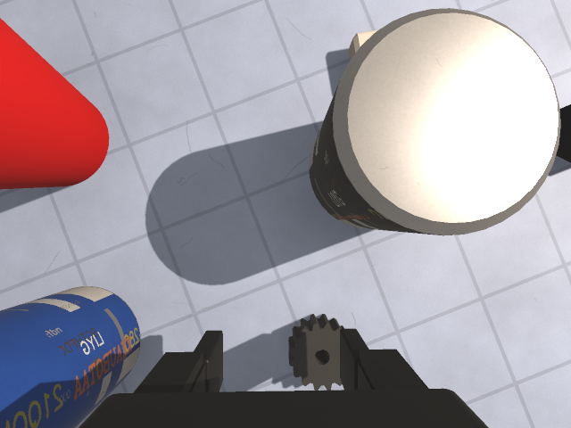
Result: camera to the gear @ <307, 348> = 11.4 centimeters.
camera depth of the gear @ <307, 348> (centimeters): 11.4
